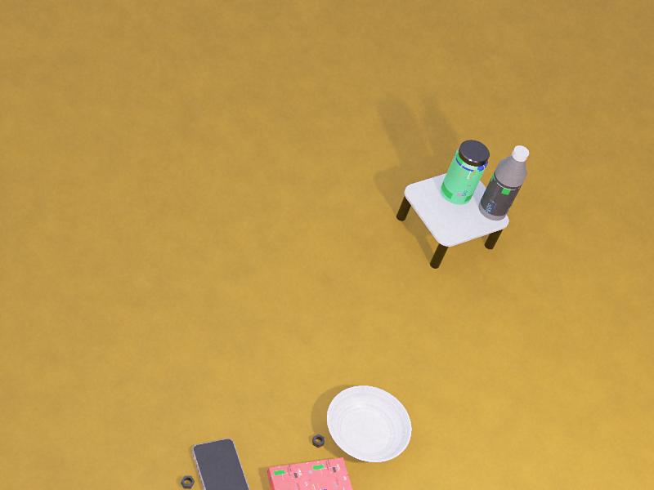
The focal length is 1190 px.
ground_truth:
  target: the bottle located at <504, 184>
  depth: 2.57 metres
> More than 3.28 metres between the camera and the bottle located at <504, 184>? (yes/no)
No
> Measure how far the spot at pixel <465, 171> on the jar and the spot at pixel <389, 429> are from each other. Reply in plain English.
Straight line: 0.59 metres.
